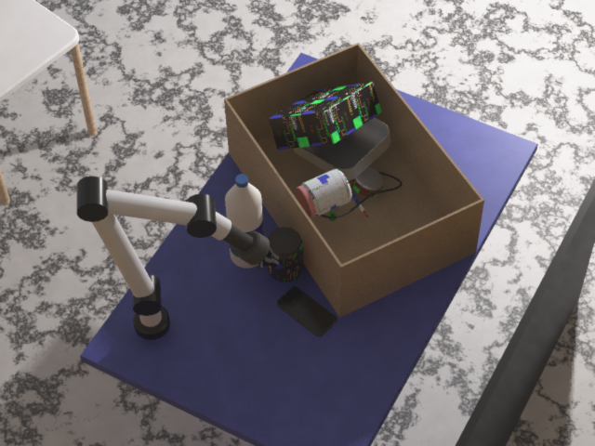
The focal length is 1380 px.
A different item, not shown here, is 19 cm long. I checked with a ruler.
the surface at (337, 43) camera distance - 481 cm
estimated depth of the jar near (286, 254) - 337 cm
